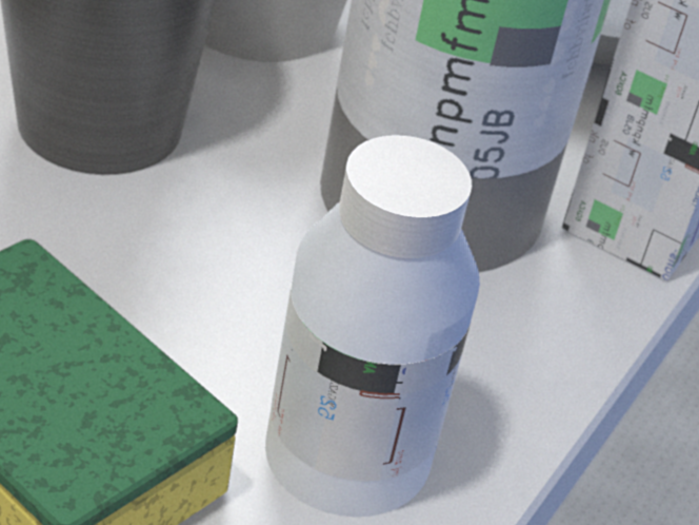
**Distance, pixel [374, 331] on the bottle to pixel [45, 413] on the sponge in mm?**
85 millimetres.

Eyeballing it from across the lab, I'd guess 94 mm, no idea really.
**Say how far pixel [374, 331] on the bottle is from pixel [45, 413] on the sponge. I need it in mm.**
85 millimetres.

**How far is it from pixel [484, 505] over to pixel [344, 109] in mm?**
132 millimetres.

